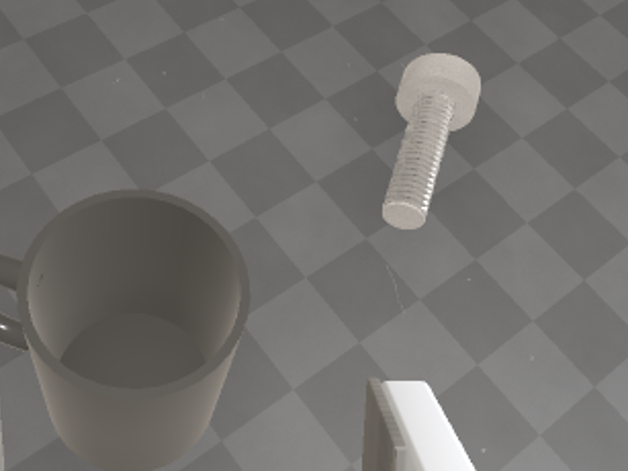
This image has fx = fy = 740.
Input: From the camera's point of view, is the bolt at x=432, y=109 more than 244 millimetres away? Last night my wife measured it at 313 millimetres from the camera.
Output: Yes.
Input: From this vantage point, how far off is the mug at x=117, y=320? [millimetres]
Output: 259 millimetres.
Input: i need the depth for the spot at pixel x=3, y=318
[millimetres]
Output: 228 millimetres.
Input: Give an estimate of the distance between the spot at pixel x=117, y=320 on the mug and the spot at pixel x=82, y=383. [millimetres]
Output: 92 millimetres.
